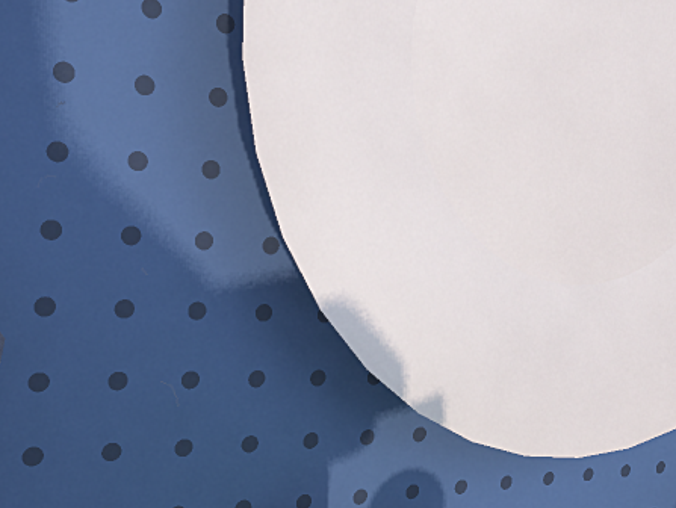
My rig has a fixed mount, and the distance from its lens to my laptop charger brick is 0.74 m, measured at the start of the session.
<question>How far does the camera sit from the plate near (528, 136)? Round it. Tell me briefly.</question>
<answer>The plate near (528, 136) sits about 0.18 m away.</answer>
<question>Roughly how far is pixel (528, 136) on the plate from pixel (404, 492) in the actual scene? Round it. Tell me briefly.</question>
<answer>It comes to 0.1 m.</answer>
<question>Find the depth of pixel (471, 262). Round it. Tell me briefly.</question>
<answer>Around 0.17 m.</answer>
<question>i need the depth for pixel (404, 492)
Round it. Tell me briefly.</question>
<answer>Maybe 0.18 m.</answer>
